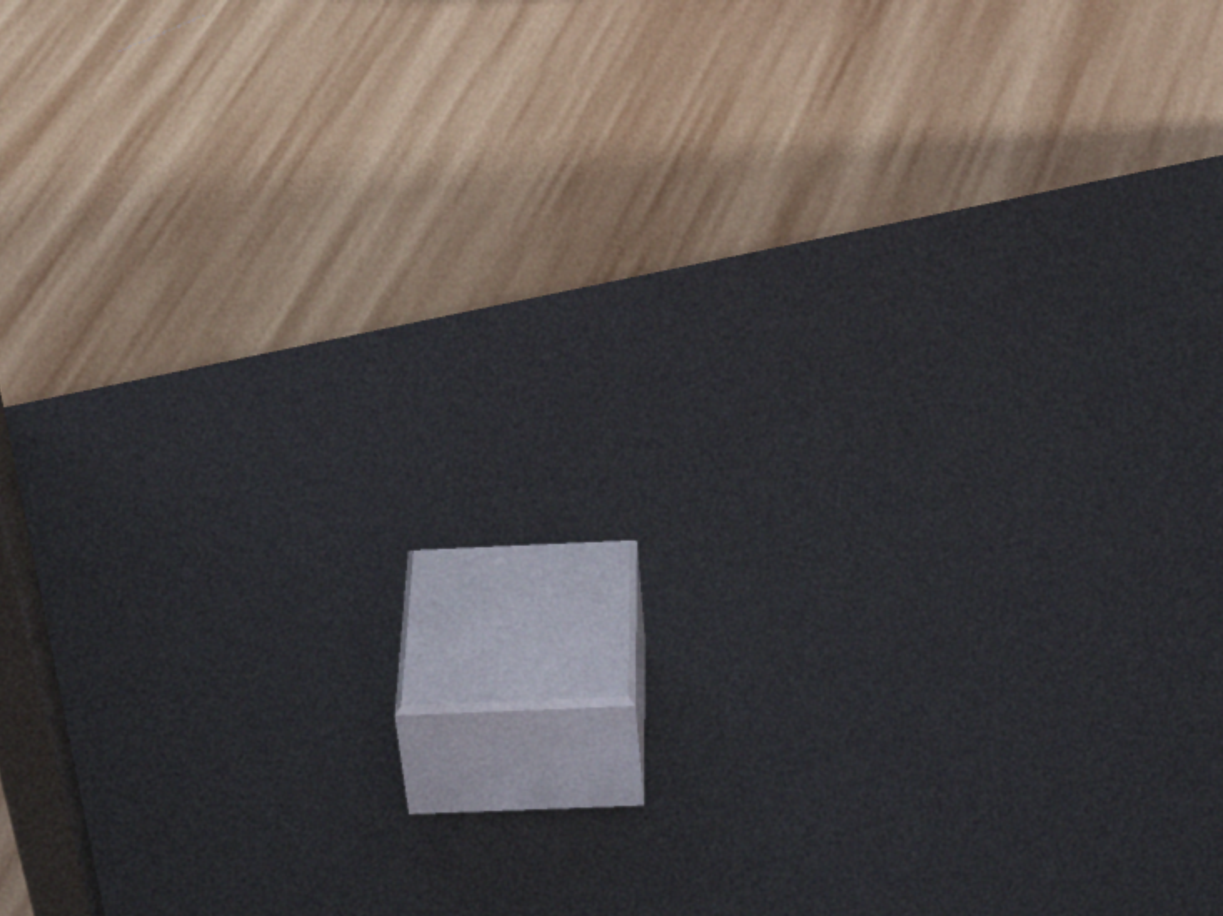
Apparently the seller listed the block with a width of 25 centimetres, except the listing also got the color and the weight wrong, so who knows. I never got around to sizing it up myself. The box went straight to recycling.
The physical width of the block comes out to 2.9 centimetres.
